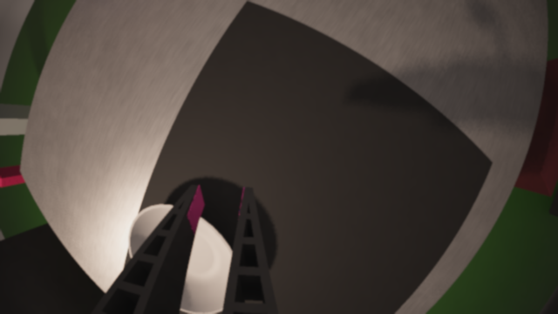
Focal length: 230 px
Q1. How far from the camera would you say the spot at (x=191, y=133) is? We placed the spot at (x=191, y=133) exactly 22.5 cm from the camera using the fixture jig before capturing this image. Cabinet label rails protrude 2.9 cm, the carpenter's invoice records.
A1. According to the information above, 22.5 cm.

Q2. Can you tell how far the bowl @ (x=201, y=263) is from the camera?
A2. 23.3 cm from the camera.

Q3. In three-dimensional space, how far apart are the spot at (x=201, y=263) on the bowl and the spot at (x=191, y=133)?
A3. It comes to 15.1 cm.

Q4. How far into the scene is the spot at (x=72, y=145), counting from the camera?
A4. 24.7 cm.

